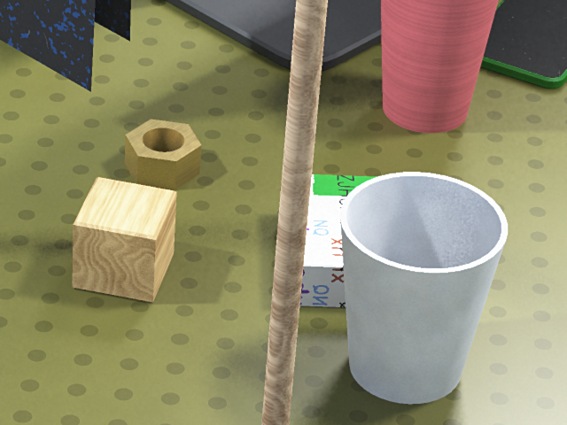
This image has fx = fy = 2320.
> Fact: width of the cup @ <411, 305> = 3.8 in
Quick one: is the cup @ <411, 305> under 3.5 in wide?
No.
